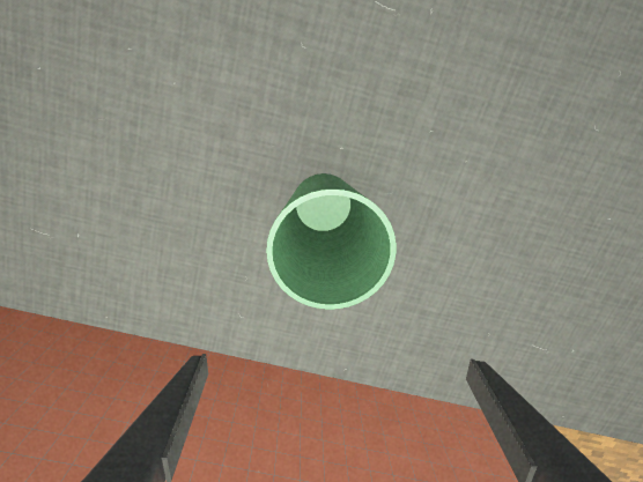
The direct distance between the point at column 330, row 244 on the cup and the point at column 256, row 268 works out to 7.5 centimeters.
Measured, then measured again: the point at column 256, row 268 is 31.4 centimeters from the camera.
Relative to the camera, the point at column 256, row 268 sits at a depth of 31.4 centimeters.
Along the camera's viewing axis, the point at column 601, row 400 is 37.7 centimeters out.
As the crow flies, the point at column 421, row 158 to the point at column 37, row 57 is 28.6 centimeters.
